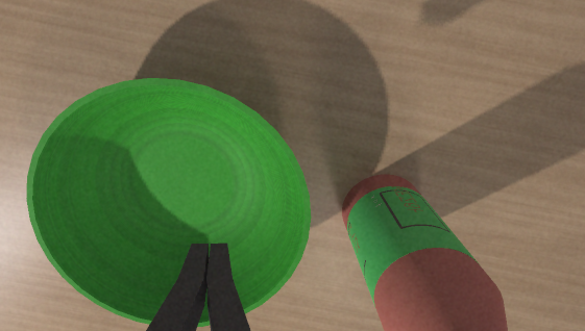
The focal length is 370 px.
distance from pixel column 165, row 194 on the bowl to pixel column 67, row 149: 6.1 cm
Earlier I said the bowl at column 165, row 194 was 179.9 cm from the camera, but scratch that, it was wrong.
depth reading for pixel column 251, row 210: 21.9 cm
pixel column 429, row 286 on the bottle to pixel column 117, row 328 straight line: 21.8 cm
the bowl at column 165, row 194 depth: 21.5 cm
